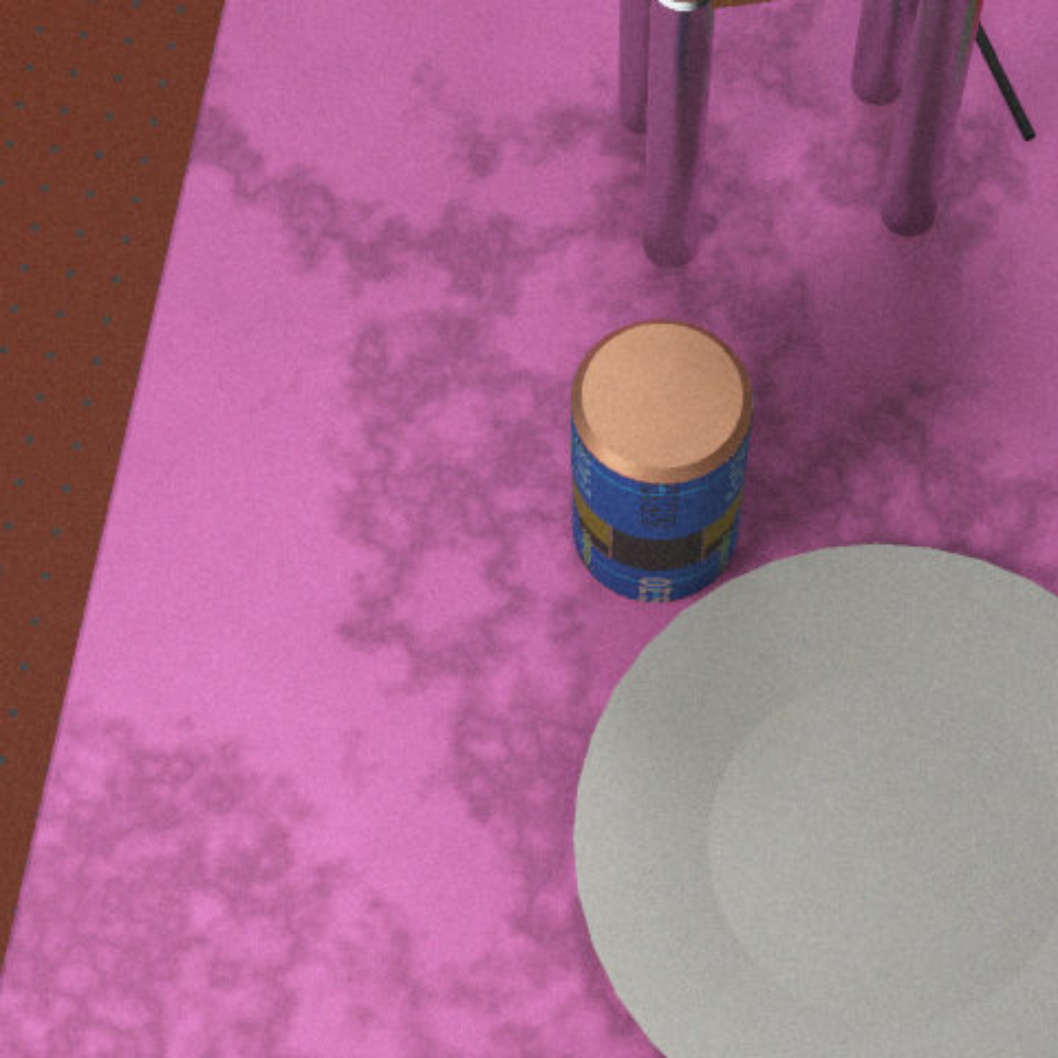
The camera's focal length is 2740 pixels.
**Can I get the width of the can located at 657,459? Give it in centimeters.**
6.4 cm

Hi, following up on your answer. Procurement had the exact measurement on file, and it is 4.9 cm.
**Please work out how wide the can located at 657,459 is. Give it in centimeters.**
4.9 cm

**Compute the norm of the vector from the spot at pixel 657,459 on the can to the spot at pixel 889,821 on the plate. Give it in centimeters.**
13.6 cm

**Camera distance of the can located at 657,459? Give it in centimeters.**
75 cm

